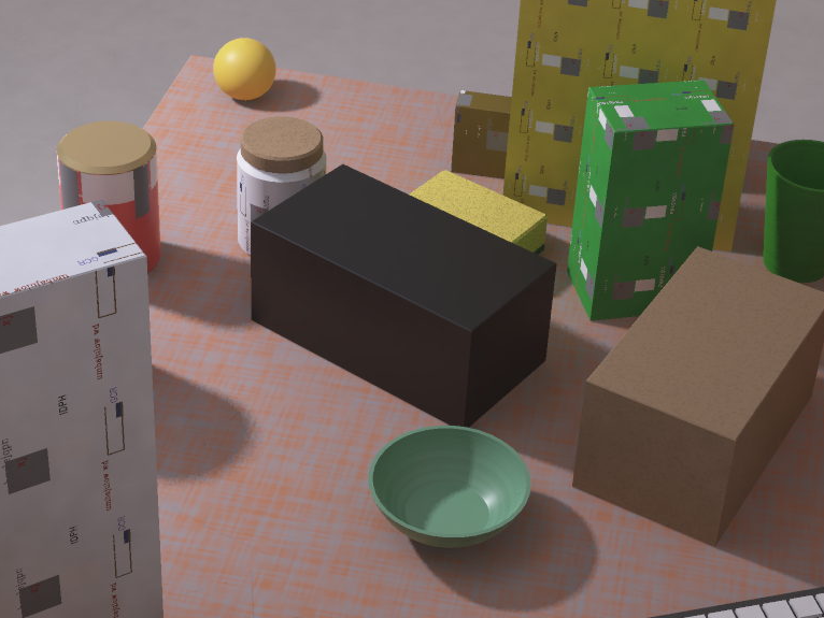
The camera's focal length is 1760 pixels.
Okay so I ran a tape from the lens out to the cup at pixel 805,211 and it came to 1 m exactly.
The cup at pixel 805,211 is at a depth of 1 m.
